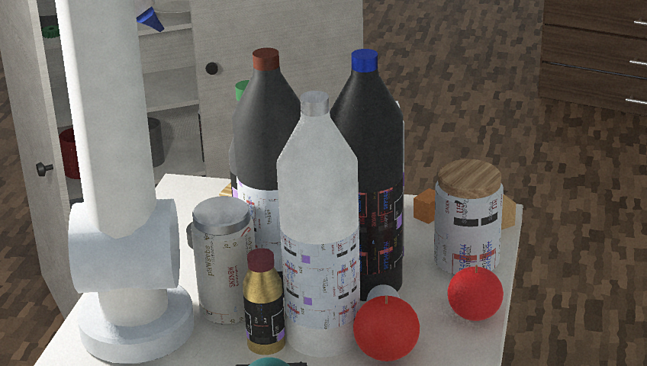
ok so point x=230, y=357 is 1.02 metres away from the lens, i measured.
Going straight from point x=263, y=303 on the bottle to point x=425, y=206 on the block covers 0.26 metres.
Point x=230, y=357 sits 1.02 metres from the camera.
